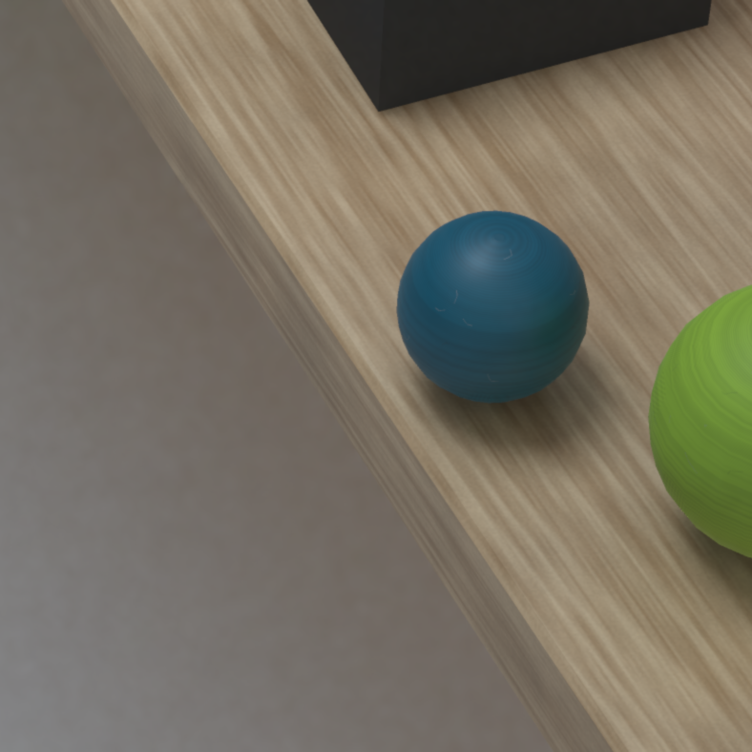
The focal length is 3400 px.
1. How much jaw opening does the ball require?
4.2 centimeters
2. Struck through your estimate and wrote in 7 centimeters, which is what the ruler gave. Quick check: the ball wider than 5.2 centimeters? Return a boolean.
true
